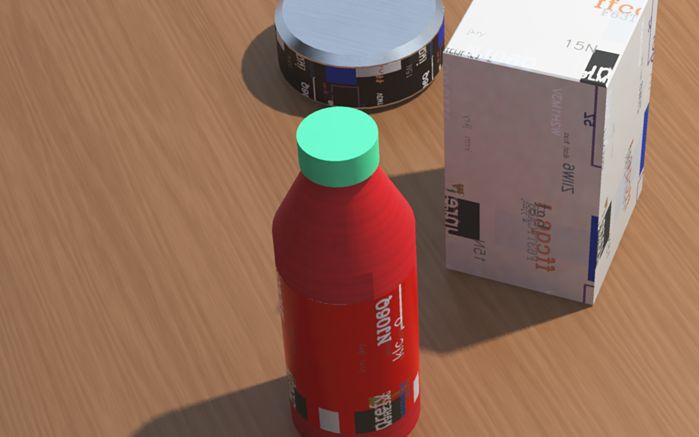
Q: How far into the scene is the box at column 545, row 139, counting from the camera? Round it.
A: 0.77 meters
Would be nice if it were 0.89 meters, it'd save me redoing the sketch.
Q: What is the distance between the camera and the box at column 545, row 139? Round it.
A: 0.77 meters
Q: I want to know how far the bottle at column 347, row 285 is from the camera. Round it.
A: 0.7 meters
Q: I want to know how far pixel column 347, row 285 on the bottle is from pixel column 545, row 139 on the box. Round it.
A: 0.12 meters
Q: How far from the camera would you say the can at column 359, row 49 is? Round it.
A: 0.91 meters
